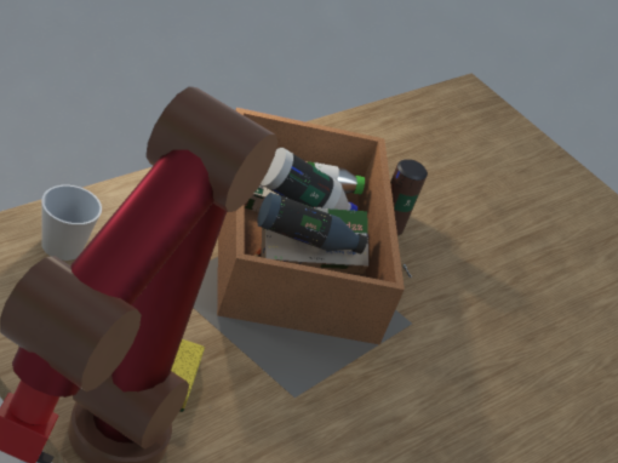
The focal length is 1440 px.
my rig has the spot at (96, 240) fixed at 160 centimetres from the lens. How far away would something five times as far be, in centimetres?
800 centimetres.
